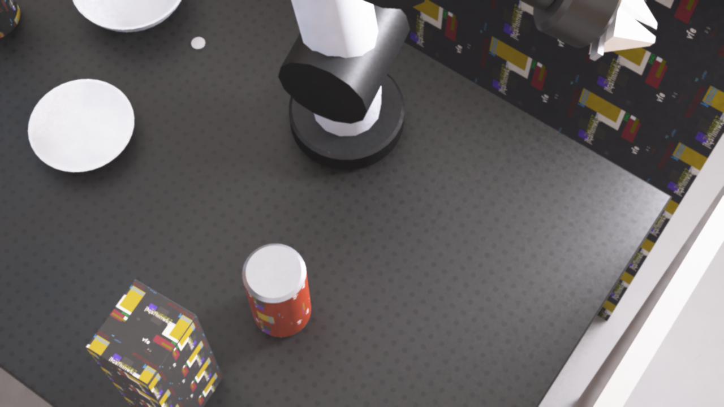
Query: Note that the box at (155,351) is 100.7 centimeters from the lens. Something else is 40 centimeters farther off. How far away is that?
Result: 140.7 centimeters
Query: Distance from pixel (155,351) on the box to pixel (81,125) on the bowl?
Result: roughly 43.5 centimeters
